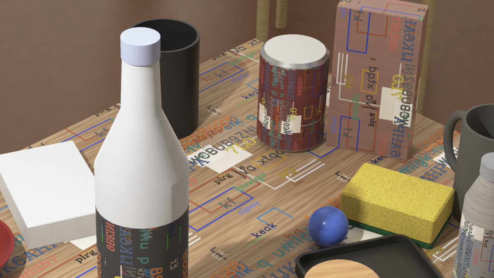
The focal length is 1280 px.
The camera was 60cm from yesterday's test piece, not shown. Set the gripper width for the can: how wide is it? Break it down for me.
Distance ≈ 137.0 cm
Endpoints: (258, 91), (326, 95)
Apparent size = √((326 − 258)² + (95 − 91)²) = 68 px
Actual size = distance × apparent size / focal length = 137.0 × 68 / 1280 = 7.3 cm
